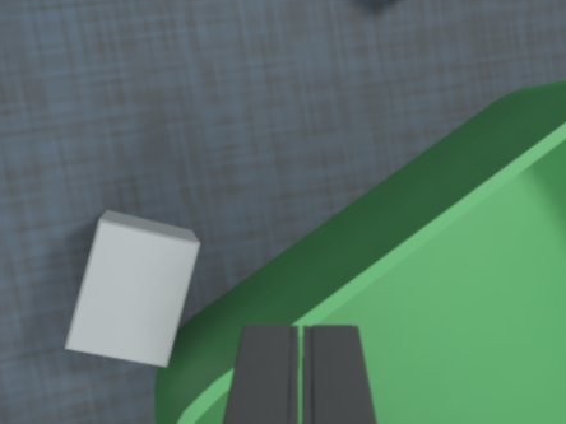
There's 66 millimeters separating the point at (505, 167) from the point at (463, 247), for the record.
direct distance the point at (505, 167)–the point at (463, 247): 66 millimeters
